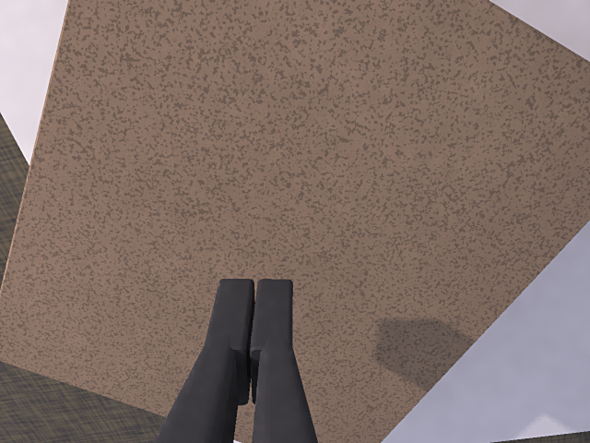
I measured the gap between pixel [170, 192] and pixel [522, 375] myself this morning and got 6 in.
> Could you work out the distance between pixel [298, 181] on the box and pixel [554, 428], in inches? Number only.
6.6
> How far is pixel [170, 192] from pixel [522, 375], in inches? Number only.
6
